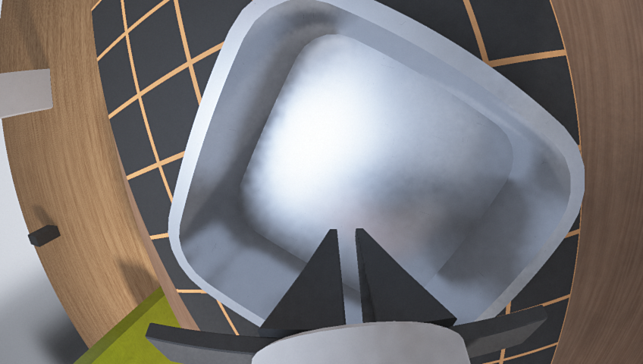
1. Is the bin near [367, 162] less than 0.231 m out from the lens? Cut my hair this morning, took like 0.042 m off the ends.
Yep
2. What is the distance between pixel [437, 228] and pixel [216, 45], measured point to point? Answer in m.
0.175 m
